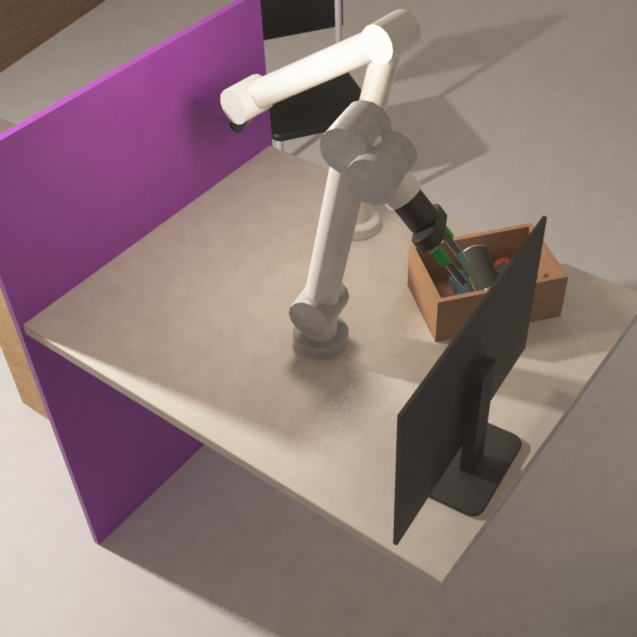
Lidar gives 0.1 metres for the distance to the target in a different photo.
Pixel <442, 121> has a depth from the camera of 4.4 metres.
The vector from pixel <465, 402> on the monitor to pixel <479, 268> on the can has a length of 0.47 metres.
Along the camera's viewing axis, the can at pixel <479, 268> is 2.03 metres out.
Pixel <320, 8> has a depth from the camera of 3.66 metres.
